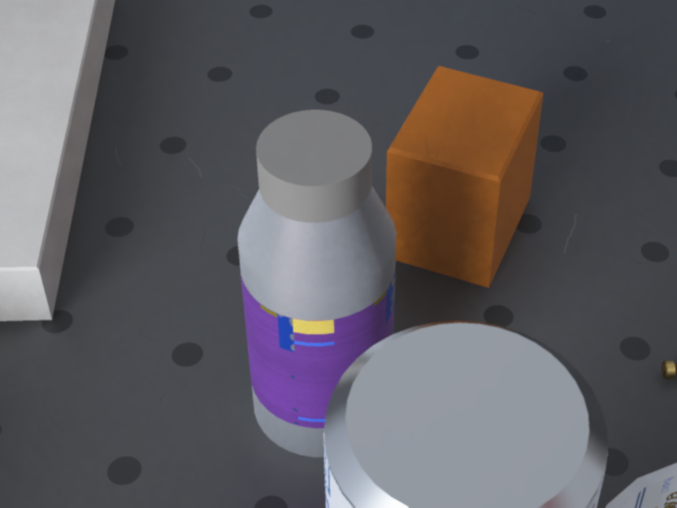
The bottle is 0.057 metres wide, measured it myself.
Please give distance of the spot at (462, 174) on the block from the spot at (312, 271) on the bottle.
0.12 metres
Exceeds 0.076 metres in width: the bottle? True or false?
false
